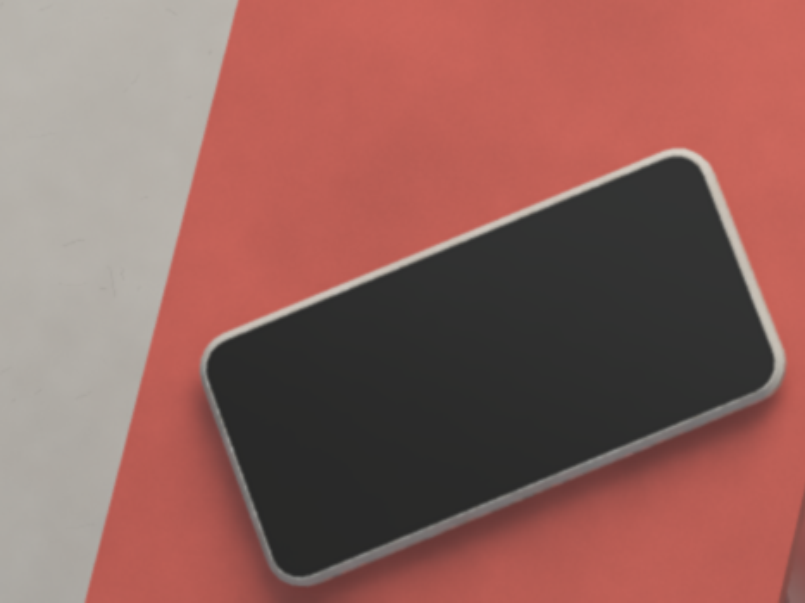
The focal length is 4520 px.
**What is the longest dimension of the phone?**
14.4 centimeters.

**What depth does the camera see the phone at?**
116.3 centimeters.

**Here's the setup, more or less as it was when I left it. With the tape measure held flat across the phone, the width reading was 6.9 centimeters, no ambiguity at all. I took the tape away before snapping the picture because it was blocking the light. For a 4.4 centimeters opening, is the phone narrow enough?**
No.

